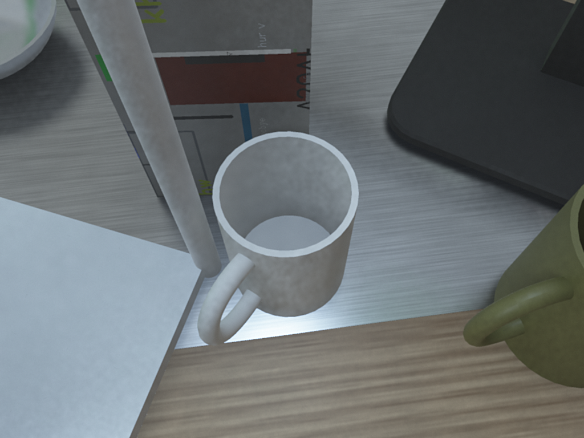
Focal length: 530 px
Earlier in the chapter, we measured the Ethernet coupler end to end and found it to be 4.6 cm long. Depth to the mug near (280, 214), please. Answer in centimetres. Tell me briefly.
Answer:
Maybe 31.7 cm.
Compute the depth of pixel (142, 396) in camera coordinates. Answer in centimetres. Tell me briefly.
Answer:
Depth: 26.3 cm.
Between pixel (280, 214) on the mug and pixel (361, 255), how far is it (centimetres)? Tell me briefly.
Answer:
Roughly 5.4 cm in a straight line.
